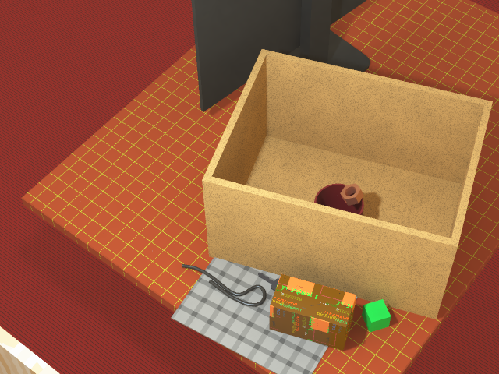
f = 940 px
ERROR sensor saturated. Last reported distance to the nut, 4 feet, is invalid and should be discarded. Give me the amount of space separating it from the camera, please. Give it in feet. 5.3 feet
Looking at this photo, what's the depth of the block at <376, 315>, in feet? 5 feet
